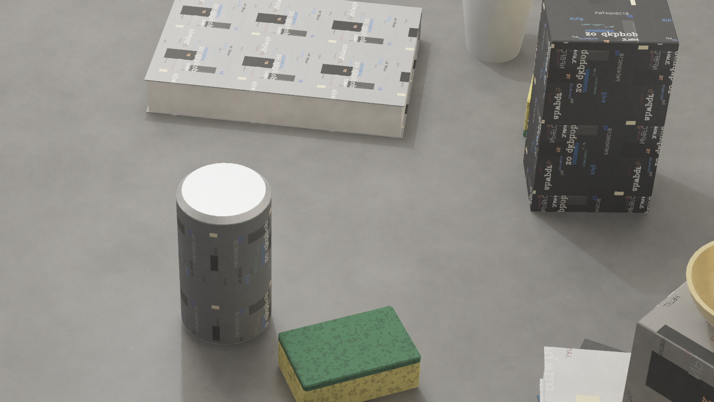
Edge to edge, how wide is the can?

Roughly 6.5 cm.

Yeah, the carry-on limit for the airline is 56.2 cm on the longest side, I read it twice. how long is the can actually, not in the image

Roughly 13.3 cm.

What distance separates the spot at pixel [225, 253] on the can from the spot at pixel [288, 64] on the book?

Roughly 31.5 cm.

